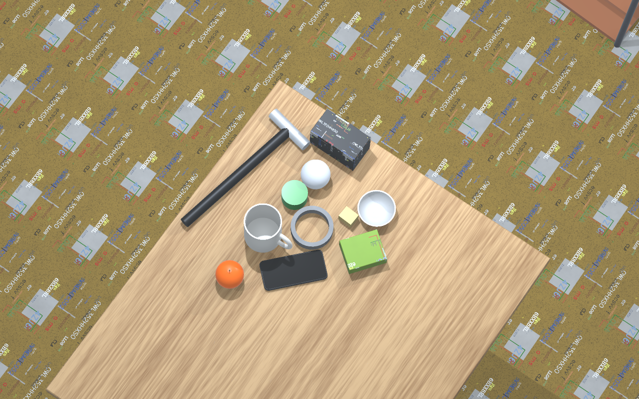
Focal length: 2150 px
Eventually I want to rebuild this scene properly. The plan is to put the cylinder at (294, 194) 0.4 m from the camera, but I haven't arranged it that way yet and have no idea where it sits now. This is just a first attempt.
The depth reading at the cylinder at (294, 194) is 4.8 m.
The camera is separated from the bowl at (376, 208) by 4.8 m.
